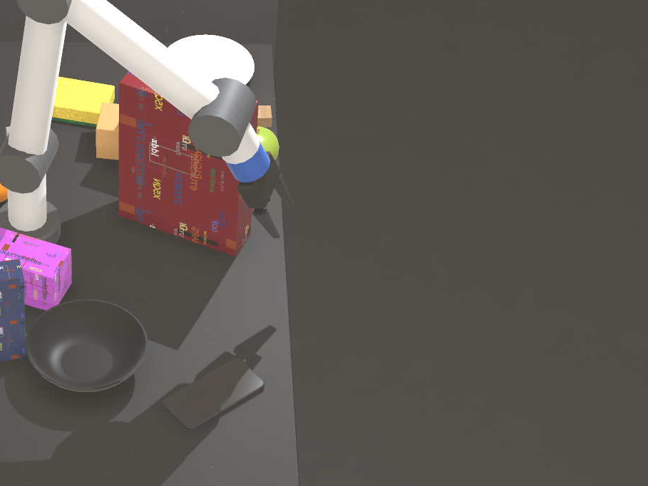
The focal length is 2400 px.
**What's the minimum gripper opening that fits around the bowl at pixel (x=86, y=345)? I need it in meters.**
Somewhere near 0.18 metres.

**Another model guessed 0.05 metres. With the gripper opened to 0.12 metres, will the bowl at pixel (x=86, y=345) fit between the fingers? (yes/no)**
no

